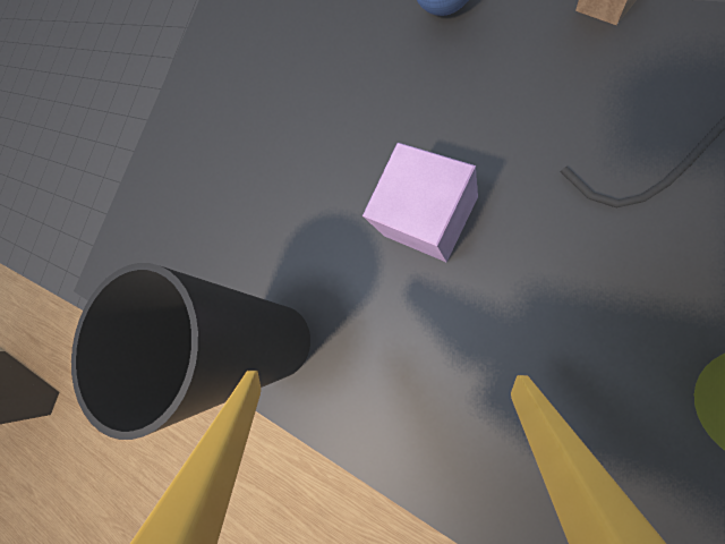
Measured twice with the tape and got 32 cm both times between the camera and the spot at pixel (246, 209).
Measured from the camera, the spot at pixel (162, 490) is 140 cm away.
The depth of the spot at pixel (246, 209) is 32 cm.
